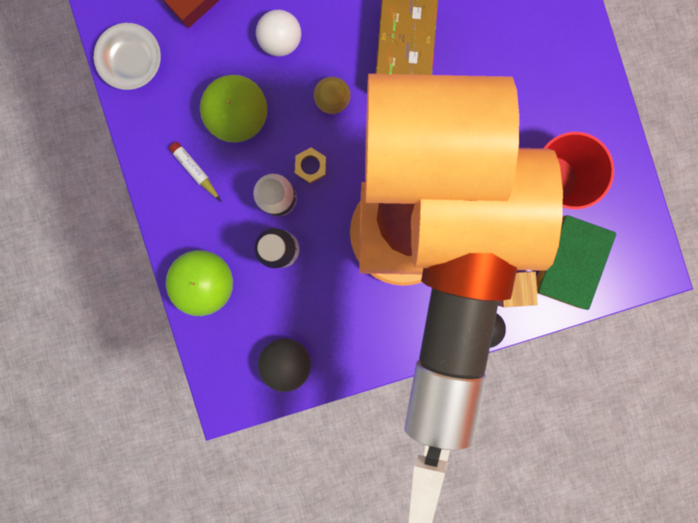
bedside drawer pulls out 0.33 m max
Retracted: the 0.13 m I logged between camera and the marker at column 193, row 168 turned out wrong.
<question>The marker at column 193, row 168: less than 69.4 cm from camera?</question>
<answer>nope</answer>
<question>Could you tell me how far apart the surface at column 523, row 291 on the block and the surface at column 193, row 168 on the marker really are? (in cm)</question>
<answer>44.4 cm</answer>
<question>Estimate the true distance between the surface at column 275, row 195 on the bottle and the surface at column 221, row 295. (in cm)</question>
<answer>14.5 cm</answer>
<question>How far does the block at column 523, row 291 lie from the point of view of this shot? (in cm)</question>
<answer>104.1 cm</answer>
